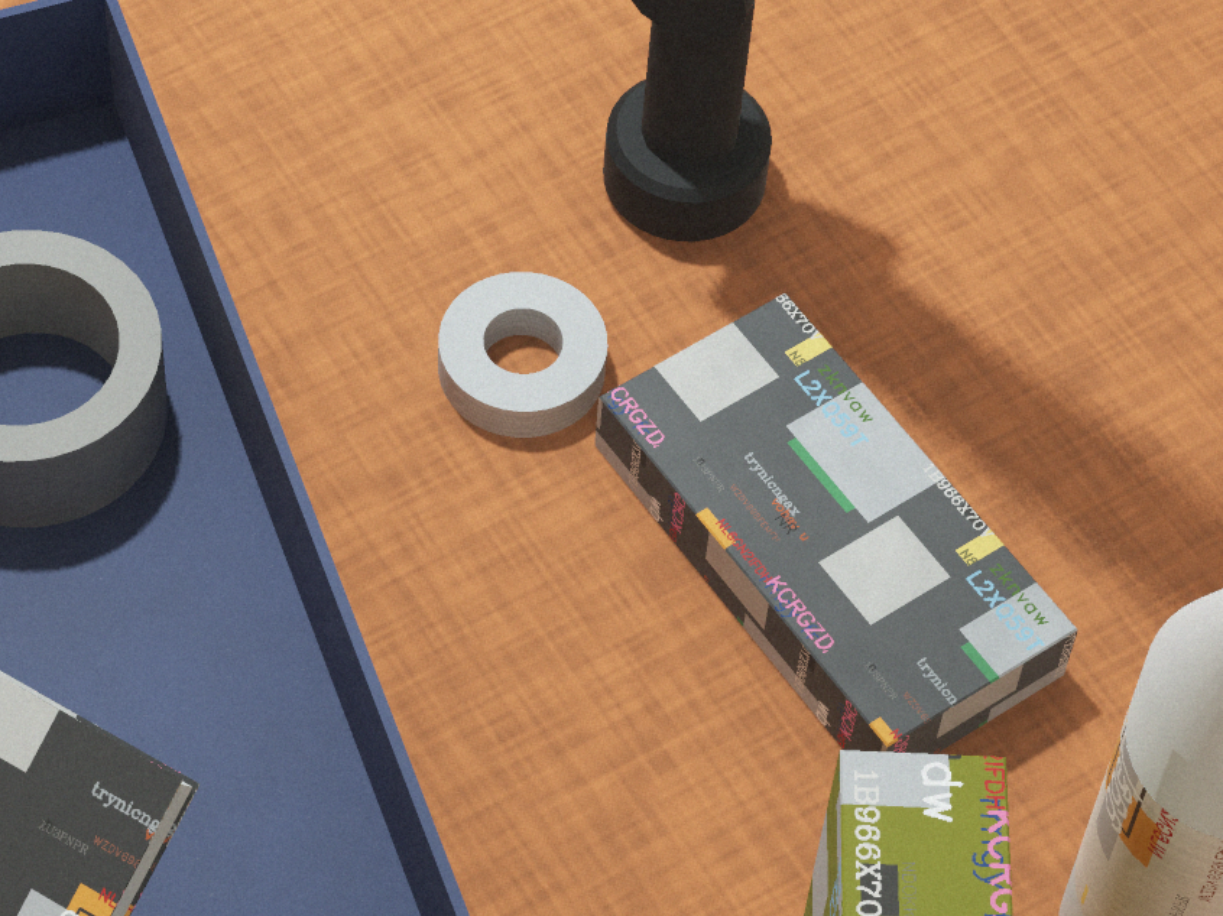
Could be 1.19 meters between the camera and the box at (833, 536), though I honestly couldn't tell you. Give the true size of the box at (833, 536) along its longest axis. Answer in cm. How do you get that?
Distance ≈ 144.8 cm
Edge pixels: (682, 350), (986, 721)
Size in pixels = √((986 − 682)² + (721 − 350)²) = 480 px
Focal length ≈ 3750 px
Physical size = distance × size in pixels ÷ focal length = 144.8 × 480 ÷ 3750 = 18.5 cm
